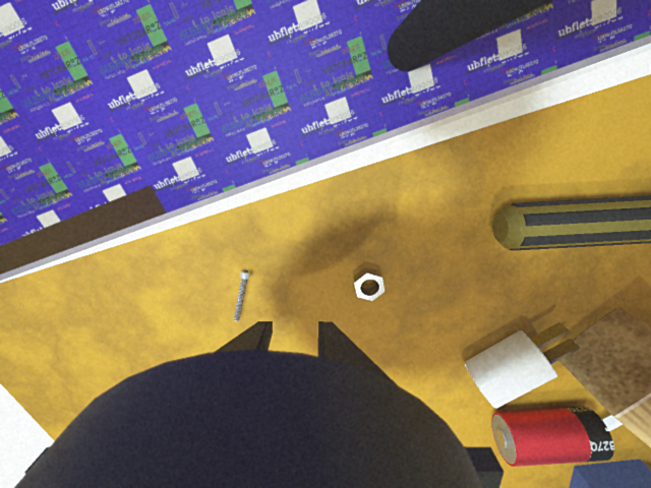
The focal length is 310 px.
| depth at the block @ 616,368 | 0.143 m |
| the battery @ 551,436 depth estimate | 0.164 m |
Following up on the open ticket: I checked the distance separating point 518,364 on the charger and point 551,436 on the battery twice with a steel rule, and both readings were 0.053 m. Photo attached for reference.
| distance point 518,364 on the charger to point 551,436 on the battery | 0.053 m |
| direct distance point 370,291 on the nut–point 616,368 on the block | 0.116 m |
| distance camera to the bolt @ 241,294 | 0.148 m |
